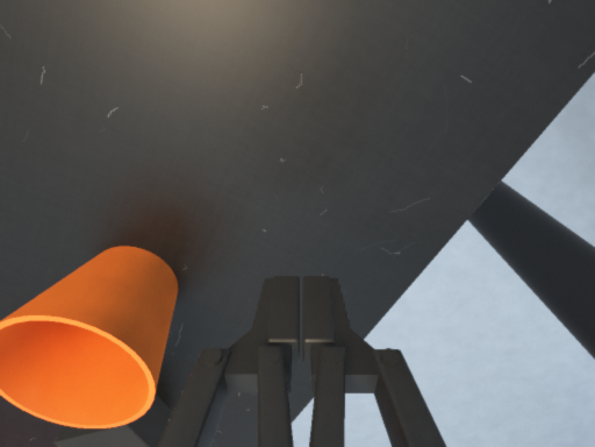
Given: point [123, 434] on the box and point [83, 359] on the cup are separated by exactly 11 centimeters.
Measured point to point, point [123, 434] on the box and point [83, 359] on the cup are 11 centimeters apart.
